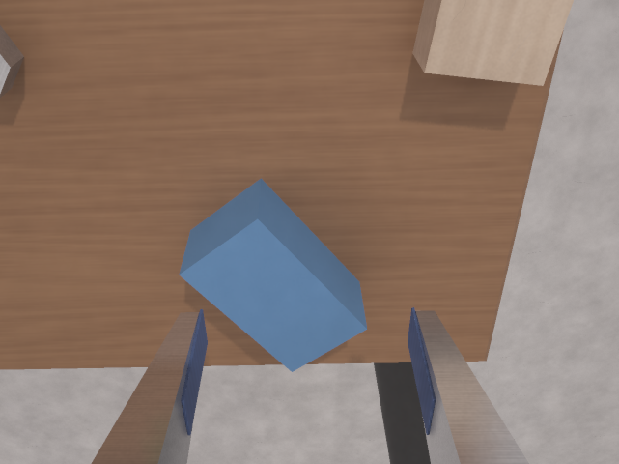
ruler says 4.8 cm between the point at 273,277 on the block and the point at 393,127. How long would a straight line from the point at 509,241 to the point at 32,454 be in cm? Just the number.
123.7
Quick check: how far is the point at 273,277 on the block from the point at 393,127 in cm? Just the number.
4.8
